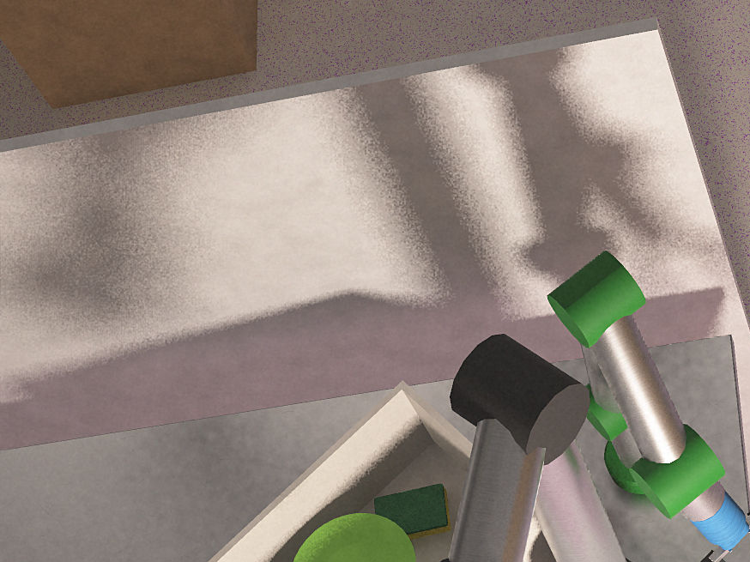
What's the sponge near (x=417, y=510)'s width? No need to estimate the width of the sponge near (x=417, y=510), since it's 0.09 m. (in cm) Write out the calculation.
Real size ≈ 9.0 cm (your figure)
No estimate is needed, so the answer is 9.0 cm.
